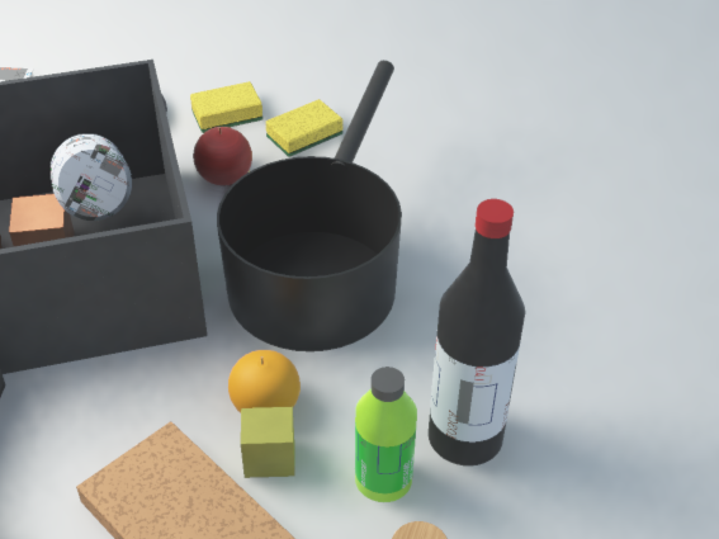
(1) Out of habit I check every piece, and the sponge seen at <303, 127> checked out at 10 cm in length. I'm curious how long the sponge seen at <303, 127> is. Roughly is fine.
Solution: 10 cm
